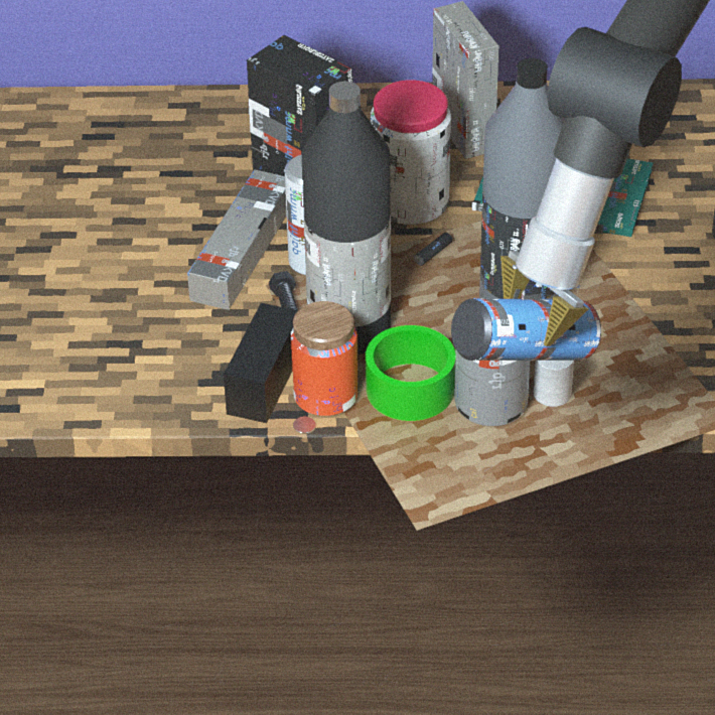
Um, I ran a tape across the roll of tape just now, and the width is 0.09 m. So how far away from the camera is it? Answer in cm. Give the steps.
Physical size = 9.0 cm (your figure)
Edges: (366, 373), (454, 373)
Size in pixels = 454 - 366 = 88 px
Focal length ≈ 2210 px
Depth = focal length × physical size / size in pixels = 2210 × 9.0 / 88 = 226.0 cm
